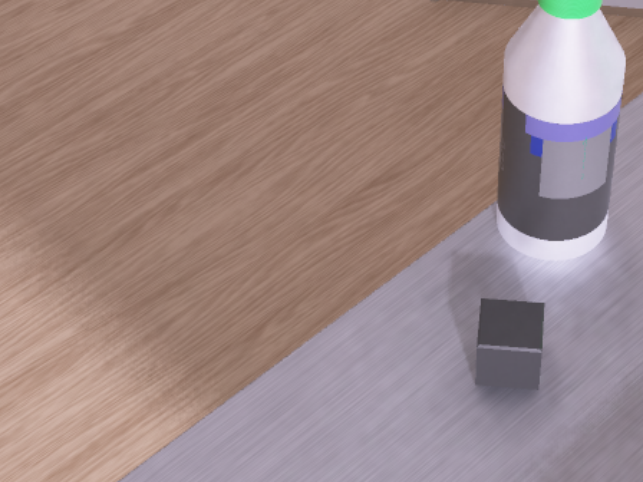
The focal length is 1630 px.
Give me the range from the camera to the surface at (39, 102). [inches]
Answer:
89.7in.
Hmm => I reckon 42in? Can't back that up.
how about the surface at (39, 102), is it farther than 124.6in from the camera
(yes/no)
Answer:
No.
